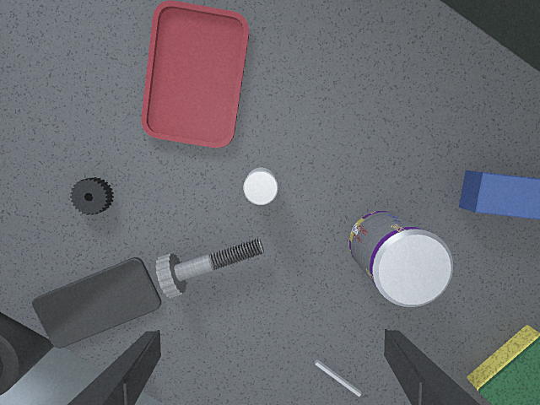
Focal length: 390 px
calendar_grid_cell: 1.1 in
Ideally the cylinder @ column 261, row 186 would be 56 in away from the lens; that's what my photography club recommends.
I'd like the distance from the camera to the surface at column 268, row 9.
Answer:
Approximately 16.6 in.
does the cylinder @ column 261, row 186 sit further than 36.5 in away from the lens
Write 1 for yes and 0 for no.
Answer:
0
